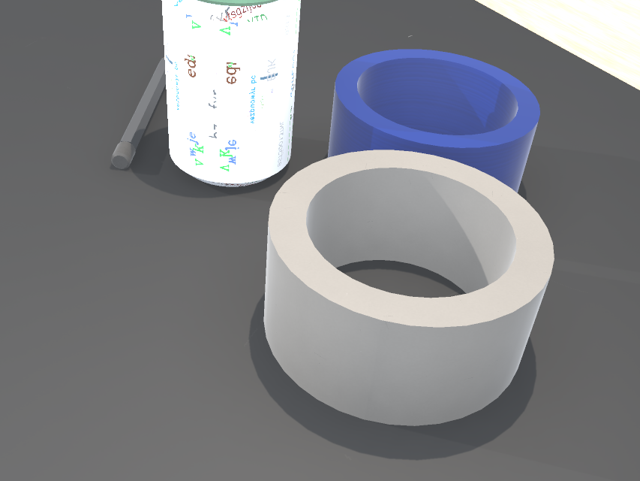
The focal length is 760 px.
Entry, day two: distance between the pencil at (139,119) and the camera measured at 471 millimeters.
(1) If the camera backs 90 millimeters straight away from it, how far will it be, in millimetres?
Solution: 561 millimeters
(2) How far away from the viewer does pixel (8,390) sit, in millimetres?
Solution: About 314 millimeters
